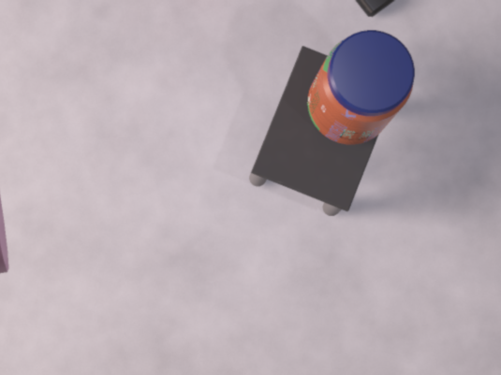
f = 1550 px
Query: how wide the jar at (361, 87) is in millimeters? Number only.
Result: 65
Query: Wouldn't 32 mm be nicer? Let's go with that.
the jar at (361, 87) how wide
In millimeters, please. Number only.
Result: 65
